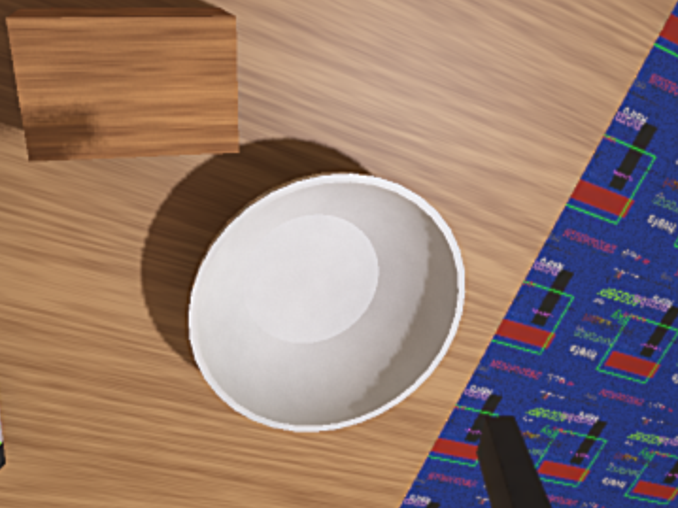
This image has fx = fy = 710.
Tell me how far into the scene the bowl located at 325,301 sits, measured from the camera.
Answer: 337 millimetres
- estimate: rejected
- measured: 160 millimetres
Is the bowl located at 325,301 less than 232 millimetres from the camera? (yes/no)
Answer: Yes
